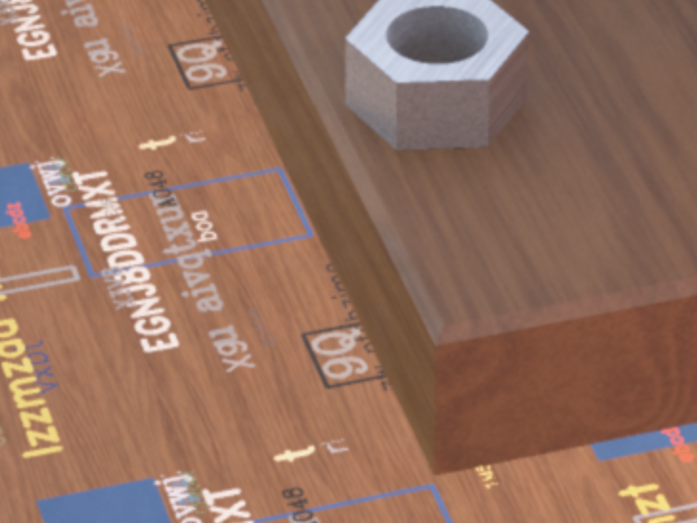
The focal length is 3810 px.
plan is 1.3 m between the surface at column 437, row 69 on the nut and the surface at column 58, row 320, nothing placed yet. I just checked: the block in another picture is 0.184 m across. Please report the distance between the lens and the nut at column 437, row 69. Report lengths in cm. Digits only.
60.7
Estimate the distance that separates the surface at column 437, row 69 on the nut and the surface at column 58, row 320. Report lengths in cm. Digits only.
144
